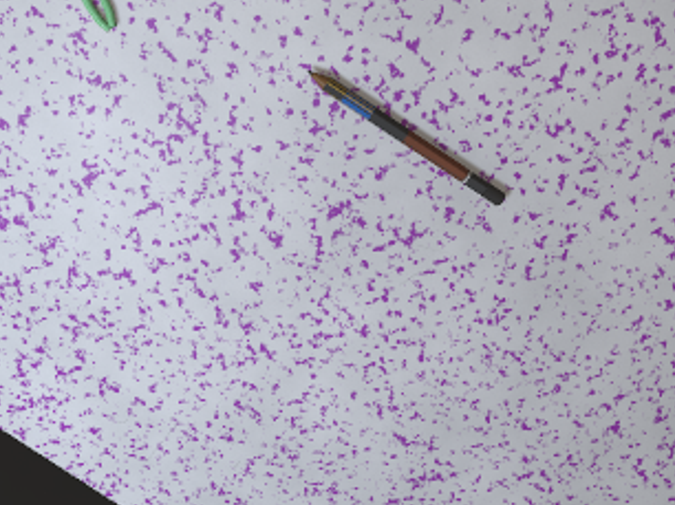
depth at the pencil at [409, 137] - 331 mm
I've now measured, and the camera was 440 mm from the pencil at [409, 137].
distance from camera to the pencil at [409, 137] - 440 mm
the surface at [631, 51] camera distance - 416 mm
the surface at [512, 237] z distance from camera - 477 mm
